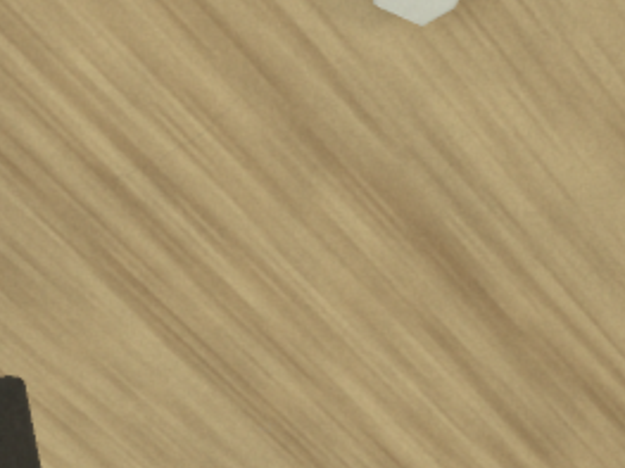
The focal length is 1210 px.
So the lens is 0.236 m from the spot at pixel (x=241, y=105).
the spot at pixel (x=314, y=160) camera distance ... 0.242 m.
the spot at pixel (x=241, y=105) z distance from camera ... 0.236 m.
